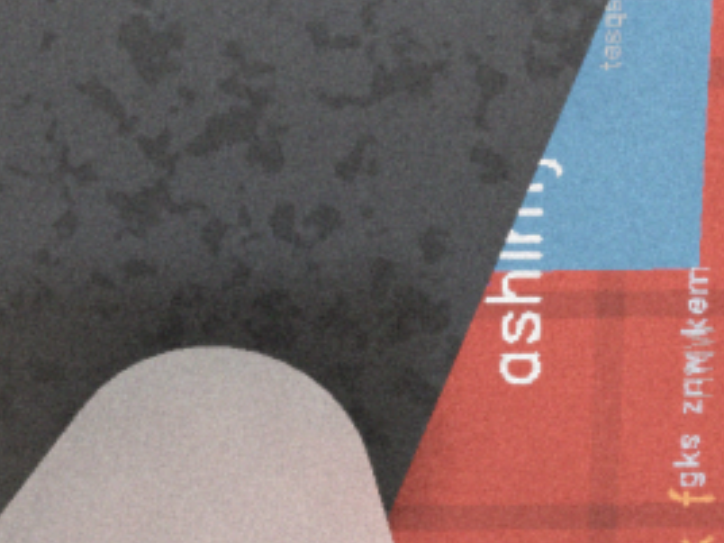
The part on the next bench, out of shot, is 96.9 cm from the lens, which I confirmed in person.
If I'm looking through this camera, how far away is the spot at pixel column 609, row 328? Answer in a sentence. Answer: The camera is 22.1 cm from the spot at pixel column 609, row 328.
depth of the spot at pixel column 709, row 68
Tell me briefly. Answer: Maybe 20.8 cm.
